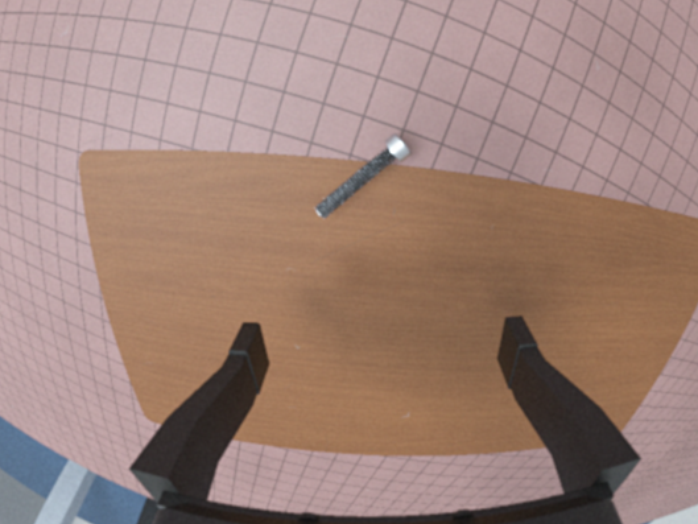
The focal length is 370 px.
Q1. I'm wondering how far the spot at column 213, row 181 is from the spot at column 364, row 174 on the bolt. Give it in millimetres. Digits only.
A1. 77

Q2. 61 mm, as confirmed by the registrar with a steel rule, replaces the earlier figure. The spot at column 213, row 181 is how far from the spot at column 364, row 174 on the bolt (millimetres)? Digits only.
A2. 61

